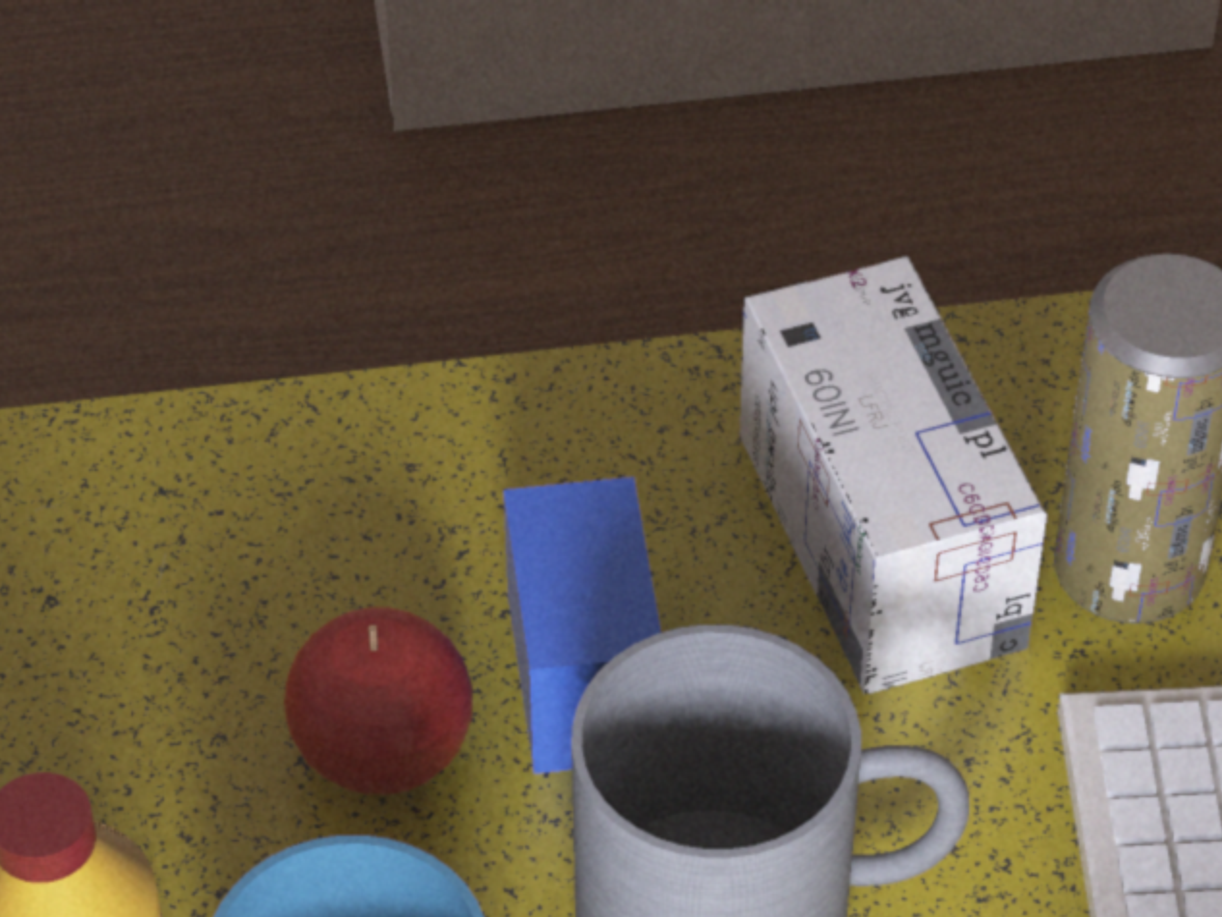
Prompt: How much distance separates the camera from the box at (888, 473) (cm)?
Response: Depth: 124 centimetres.

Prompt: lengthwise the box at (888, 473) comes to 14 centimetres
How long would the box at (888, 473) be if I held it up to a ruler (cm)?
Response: It's 14 centimetres.

